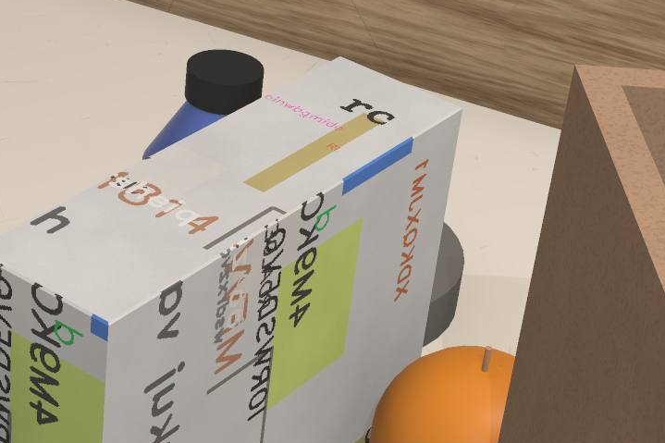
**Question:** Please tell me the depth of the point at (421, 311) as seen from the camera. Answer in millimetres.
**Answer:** 719

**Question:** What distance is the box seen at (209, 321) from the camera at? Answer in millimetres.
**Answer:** 582

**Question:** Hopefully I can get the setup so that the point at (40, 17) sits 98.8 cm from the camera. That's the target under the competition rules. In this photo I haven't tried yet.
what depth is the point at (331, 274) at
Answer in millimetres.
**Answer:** 641

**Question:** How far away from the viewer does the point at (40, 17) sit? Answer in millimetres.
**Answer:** 1041

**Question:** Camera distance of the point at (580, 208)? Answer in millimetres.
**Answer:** 539

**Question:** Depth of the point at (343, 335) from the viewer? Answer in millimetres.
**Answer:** 668

